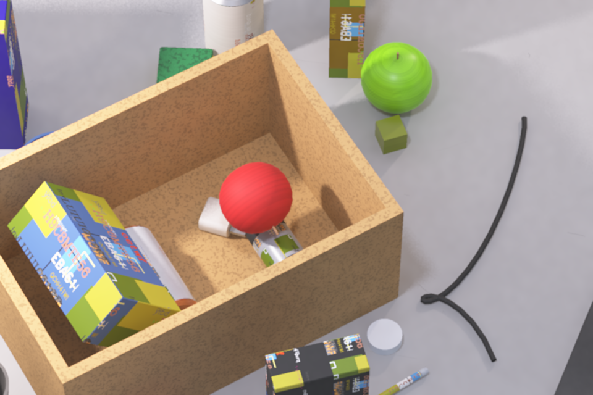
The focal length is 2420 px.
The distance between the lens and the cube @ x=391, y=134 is 2.6 meters.
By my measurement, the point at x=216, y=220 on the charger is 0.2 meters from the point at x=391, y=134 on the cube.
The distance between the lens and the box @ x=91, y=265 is 2.2 meters.
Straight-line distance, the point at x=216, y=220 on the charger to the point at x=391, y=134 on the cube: 0.2 meters.
